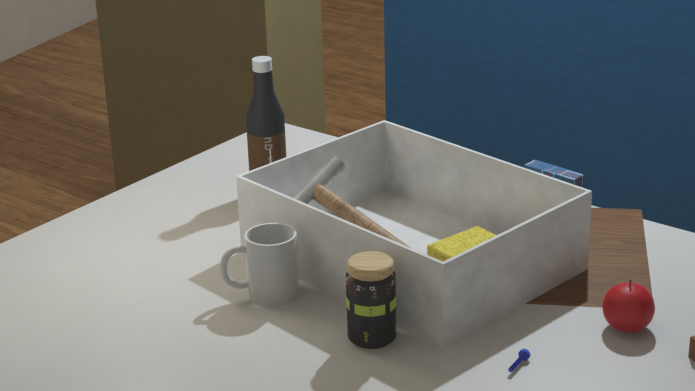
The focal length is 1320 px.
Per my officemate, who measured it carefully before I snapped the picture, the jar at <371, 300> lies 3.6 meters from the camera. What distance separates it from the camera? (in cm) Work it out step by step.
Distance = 360.0 cm (as stated)
There's nothing to calculate: the depth is 360.0 cm.
